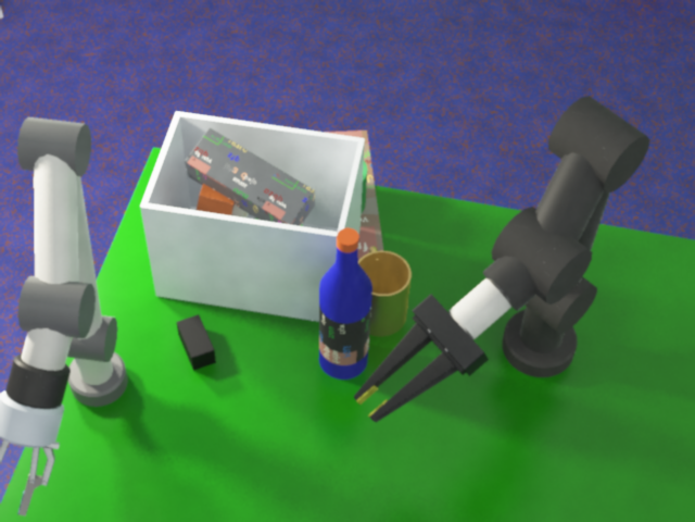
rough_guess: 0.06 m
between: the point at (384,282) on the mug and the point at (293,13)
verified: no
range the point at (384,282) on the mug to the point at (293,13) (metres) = 2.02
